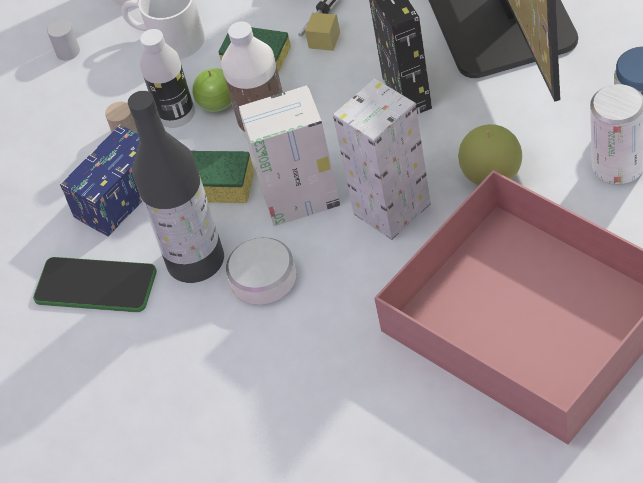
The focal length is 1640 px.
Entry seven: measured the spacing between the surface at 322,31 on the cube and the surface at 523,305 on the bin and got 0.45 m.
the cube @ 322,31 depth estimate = 1.95 m
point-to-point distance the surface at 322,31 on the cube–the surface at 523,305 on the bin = 0.45 m
